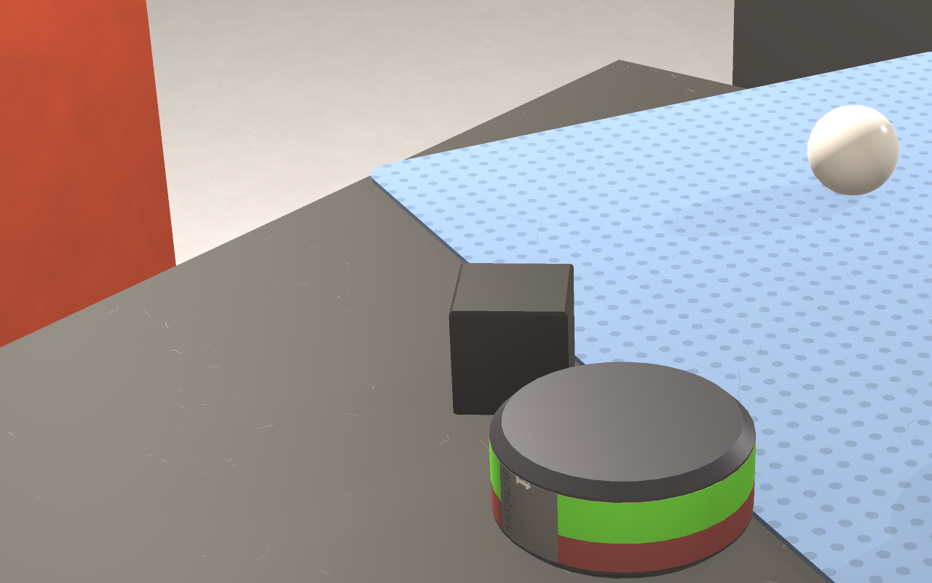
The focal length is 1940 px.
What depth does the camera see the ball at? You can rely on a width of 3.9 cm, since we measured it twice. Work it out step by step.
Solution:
Actual size = 3.9 cm (from the question)
Opposite edges: (807, 150), (898, 150)
Apparent size = 898 − 807 = 91 px
Distance = focal length × actual size ÷ apparent size = 1940 × 3.9 ÷ 91 = 83.1 cm
